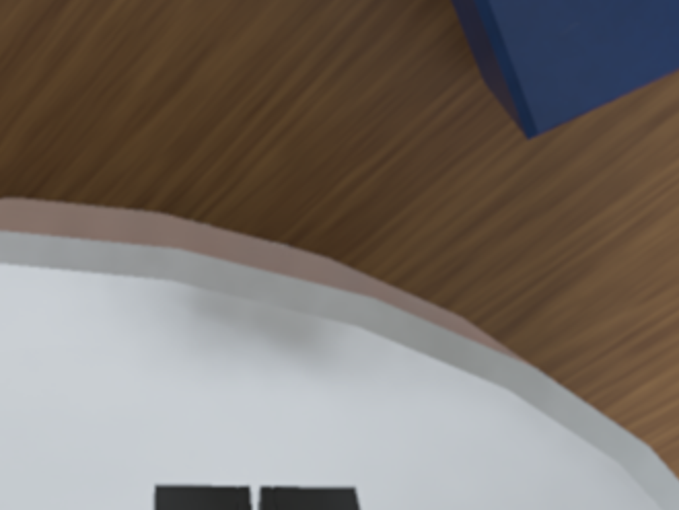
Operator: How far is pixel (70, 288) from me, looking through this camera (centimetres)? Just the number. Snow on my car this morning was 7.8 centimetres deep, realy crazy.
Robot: 11.5
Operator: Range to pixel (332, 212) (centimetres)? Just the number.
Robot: 12.3
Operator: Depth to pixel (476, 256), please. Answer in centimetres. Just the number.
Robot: 13.2
